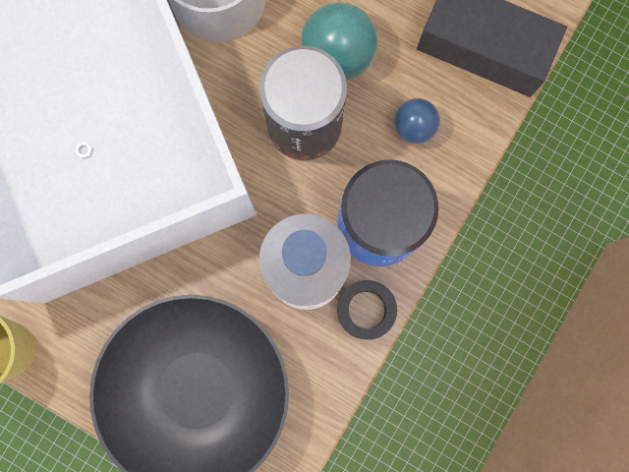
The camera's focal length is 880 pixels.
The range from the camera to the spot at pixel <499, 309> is 170.3 cm.
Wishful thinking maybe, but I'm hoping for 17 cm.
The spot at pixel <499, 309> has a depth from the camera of 170.3 cm.
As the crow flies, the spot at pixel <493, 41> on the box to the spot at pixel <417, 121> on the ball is 9.2 cm.
